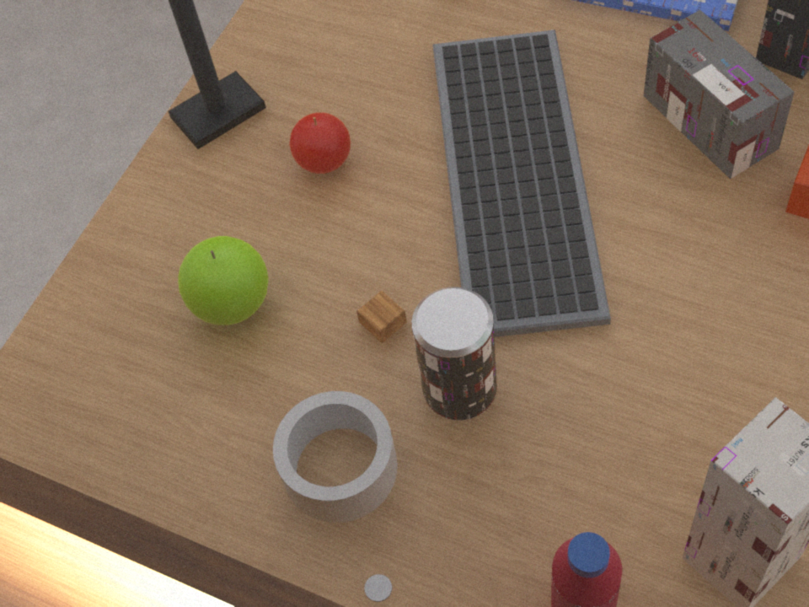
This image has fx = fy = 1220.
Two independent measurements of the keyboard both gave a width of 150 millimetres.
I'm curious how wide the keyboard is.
150 millimetres

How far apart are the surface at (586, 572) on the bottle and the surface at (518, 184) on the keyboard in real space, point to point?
505 millimetres

